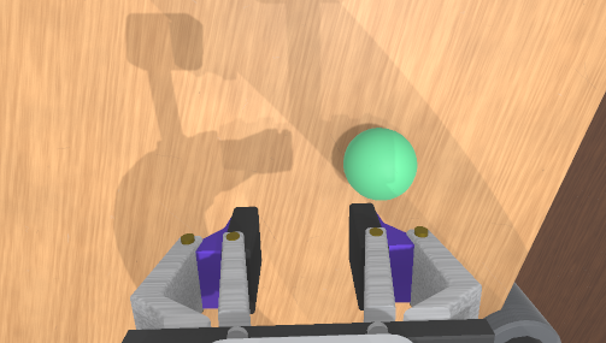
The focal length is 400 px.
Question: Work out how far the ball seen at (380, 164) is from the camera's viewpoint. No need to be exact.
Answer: Roughly 0.29 m from the viewpoint.

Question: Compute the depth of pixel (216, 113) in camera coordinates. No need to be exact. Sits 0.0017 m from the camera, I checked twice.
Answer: About 0.32 m, going by the photo. Is 0.0017 m a typo?

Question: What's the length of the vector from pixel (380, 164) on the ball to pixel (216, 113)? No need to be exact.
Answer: 0.14 m

